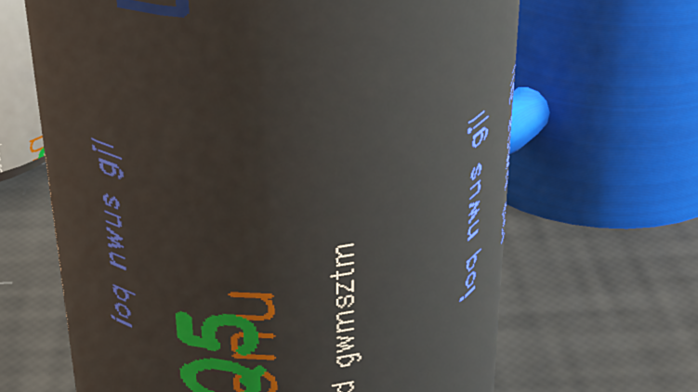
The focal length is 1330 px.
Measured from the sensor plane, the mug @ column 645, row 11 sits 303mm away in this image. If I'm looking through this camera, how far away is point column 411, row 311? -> 222mm.
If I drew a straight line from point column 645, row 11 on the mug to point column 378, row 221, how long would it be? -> 121mm.
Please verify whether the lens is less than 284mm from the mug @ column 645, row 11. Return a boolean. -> False
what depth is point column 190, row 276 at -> 212mm.
